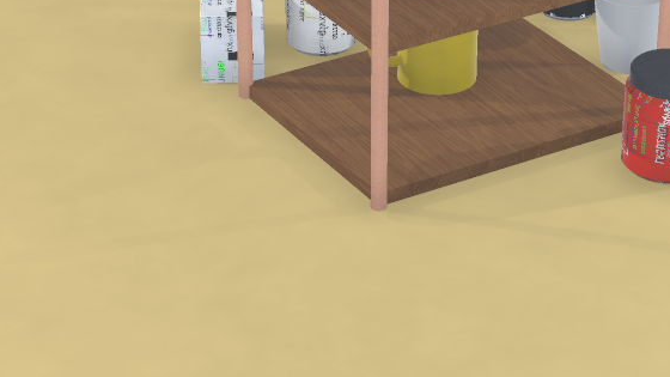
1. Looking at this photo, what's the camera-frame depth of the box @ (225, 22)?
roughly 2.18 m
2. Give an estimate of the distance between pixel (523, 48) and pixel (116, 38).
roughly 0.42 m
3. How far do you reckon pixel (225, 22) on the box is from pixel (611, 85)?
roughly 0.38 m
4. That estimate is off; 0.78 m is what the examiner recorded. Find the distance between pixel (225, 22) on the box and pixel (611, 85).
0.78 m
